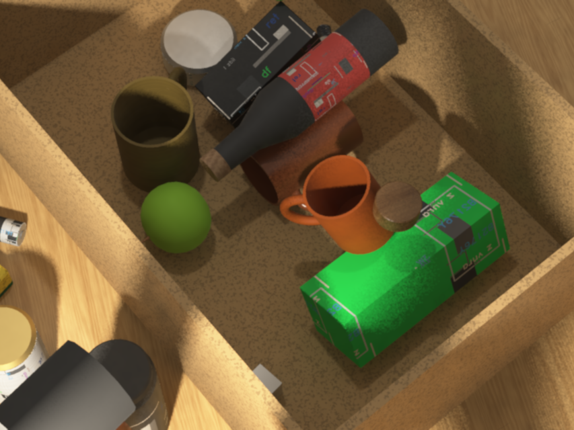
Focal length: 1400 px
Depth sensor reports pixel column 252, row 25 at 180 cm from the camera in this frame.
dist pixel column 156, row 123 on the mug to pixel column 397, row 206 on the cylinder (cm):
38
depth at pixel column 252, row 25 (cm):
180
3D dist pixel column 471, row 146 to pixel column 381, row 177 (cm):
11
